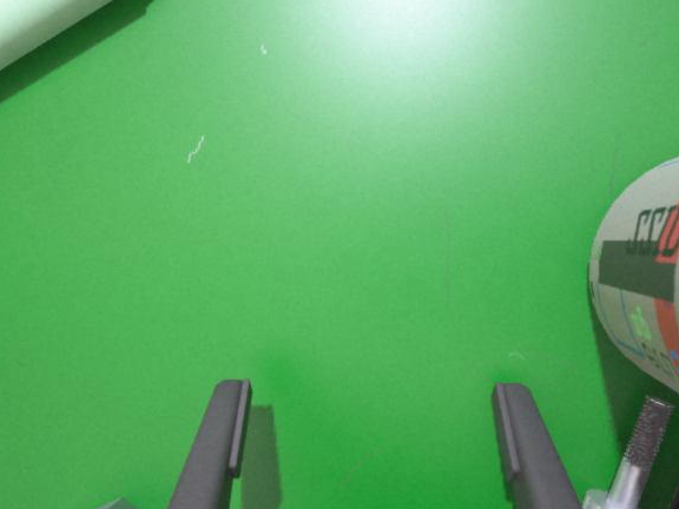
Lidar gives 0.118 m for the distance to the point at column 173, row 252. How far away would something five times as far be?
0.59 m.
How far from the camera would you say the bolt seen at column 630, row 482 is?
0.095 m.
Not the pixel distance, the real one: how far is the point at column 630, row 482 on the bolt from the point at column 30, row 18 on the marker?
0.143 m.
